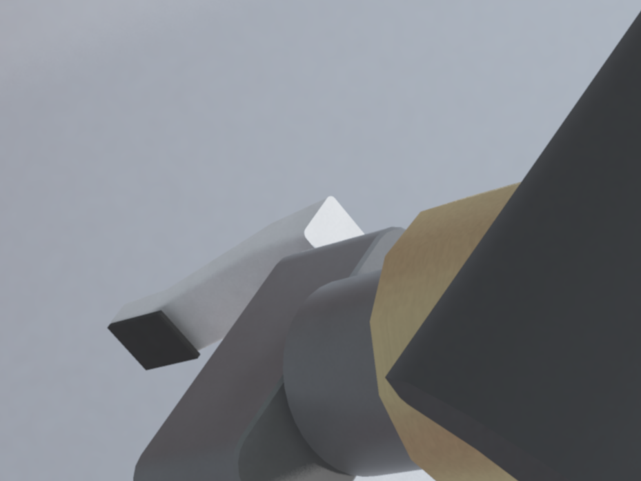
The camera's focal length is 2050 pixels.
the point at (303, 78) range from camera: 1676 mm
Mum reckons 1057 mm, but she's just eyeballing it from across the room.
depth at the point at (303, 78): 1676 mm
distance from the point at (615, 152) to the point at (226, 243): 1244 mm
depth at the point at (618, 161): 417 mm
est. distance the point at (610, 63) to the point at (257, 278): 203 mm
